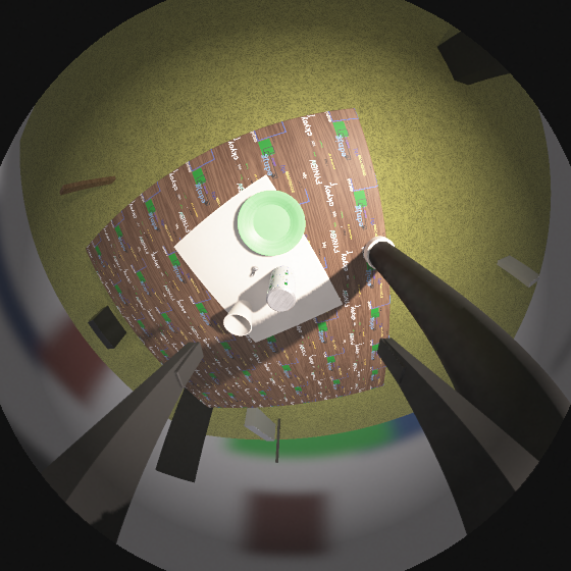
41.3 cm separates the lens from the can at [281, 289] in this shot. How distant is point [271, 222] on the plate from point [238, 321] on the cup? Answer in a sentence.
I get 31.2 cm.
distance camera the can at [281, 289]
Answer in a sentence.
That's 41.3 cm.
